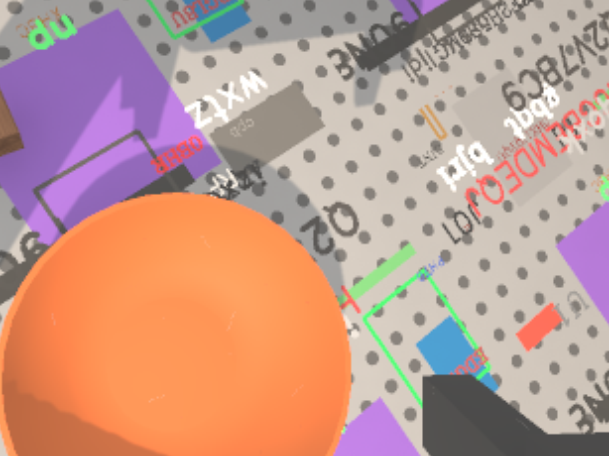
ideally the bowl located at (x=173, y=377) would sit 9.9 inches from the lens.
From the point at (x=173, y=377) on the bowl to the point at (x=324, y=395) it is 3 inches.
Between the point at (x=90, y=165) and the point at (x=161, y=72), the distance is 2.7 inches.
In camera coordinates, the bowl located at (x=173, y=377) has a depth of 10.8 inches.
